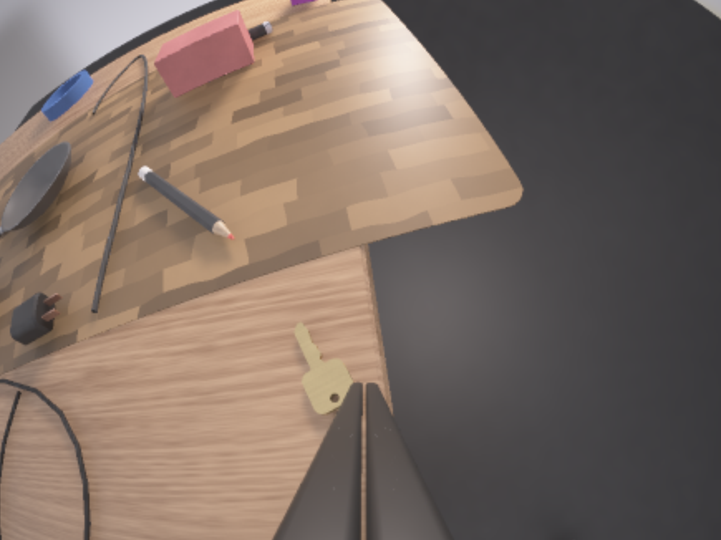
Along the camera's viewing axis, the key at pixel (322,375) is 15.2 centimetres out.
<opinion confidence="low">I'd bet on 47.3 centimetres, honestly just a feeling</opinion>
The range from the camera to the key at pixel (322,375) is 15.2 centimetres.
